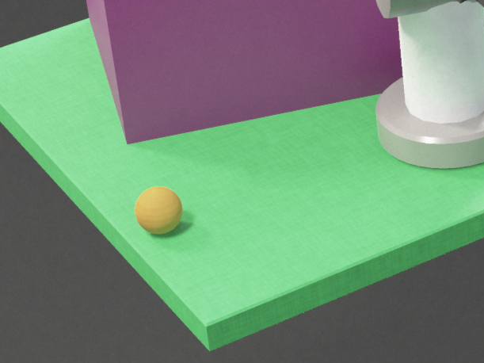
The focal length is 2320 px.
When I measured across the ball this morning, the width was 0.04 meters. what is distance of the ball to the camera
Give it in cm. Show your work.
Real size: about 4.0 cm (from the question)
Endpoints: (135, 210), (182, 210)
Size in the image = 182 - 135 = 47 px
Distance = focal length * real size / size in the image = 2320 * 4.0 / 47 = 197.4 cm
